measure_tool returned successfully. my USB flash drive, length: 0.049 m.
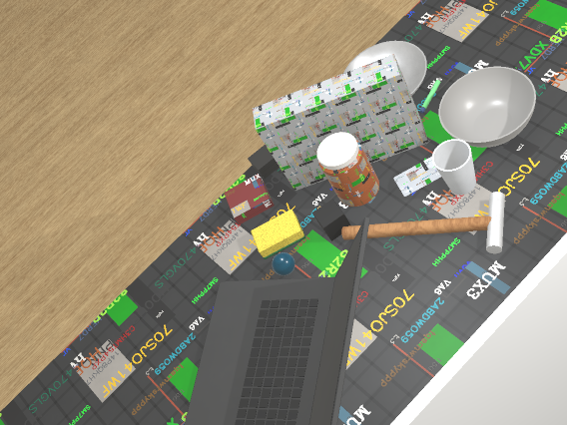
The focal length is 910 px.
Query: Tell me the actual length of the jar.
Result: 0.14 m
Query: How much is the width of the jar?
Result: 0.08 m
